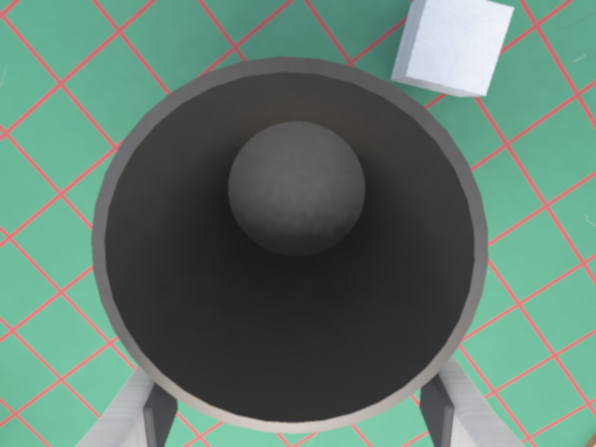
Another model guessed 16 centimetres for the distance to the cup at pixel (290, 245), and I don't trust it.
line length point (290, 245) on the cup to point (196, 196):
5.5 centimetres
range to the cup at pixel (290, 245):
19.5 centimetres
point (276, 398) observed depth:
12.1 centimetres
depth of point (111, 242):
10.5 centimetres
